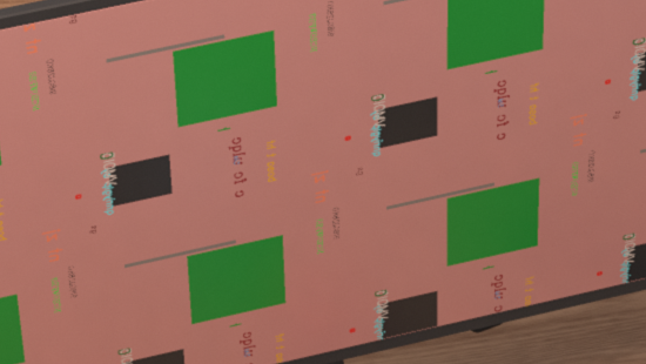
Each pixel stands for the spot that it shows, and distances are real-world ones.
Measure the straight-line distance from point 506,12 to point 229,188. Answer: about 0.19 m
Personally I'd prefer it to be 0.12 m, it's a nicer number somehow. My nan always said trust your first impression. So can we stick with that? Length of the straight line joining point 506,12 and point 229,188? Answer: about 0.19 m
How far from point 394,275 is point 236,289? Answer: about 0.1 m
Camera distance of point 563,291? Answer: about 2.15 m
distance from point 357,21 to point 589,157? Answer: about 0.21 m
